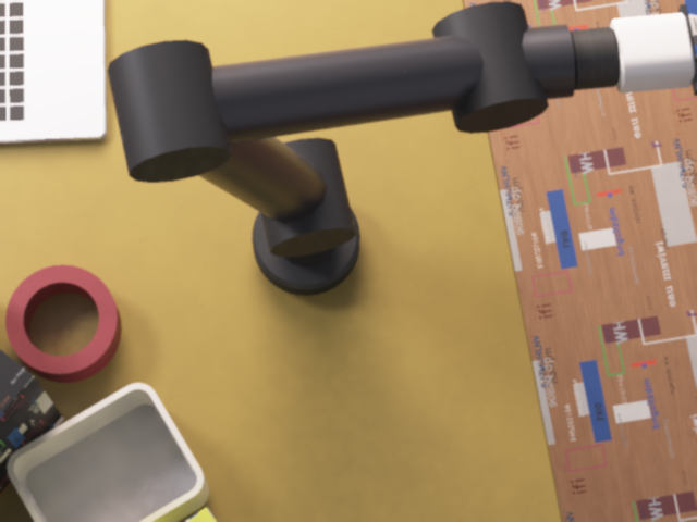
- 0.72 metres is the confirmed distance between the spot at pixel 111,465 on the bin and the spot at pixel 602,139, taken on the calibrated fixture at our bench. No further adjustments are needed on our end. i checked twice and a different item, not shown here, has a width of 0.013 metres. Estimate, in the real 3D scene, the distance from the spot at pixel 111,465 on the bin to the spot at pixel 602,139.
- That's given as 0.72 metres.
